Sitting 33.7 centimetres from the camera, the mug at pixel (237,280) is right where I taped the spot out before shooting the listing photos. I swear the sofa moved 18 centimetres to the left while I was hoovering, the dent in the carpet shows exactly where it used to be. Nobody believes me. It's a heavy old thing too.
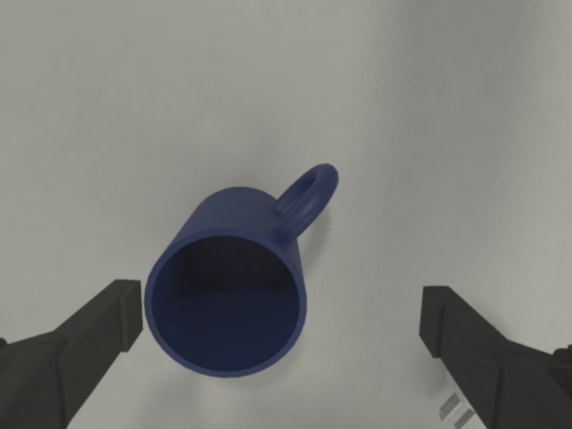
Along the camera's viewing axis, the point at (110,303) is 17.1 centimetres out.
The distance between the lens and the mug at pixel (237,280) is 33.7 centimetres.
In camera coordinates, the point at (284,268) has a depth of 33.6 centimetres.
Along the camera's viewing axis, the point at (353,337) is 35.7 centimetres out.
